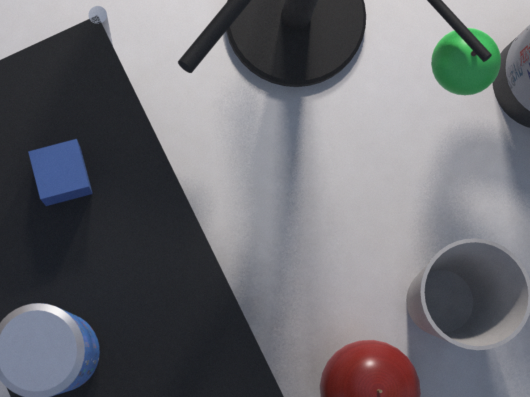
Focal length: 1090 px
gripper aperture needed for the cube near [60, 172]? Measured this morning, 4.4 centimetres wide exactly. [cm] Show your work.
Physical size ≈ 4.4 cm (given)
So the width is 4.4 cm.
